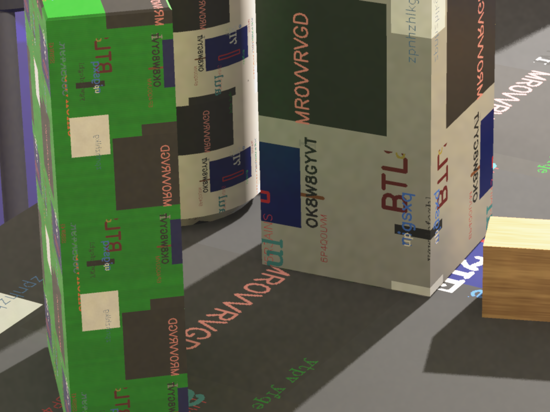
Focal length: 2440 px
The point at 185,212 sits 102 centimetres from the camera.
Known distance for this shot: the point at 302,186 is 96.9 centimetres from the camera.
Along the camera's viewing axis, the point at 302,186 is 96.9 centimetres out.
